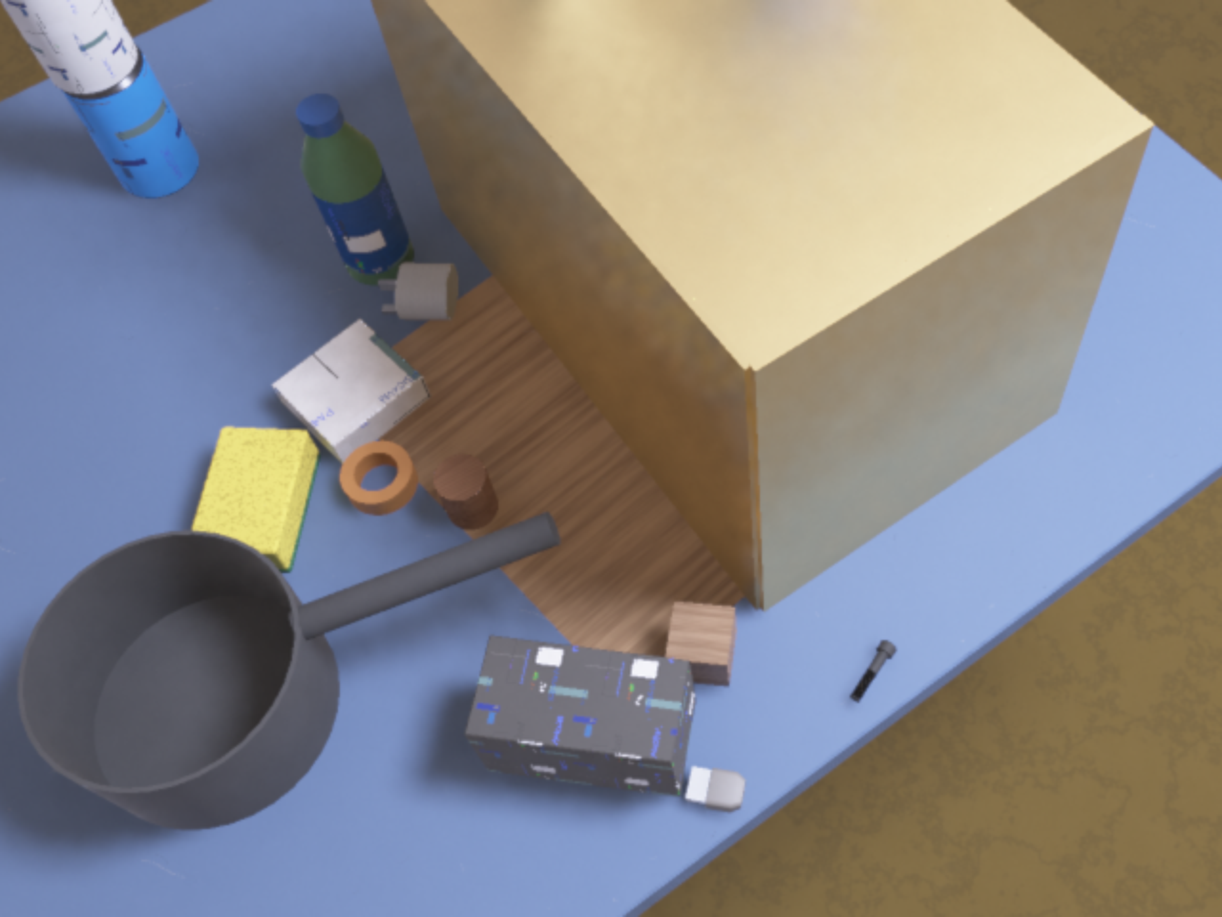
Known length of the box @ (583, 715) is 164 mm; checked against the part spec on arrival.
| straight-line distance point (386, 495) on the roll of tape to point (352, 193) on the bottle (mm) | 275 |
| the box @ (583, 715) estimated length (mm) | 164 |
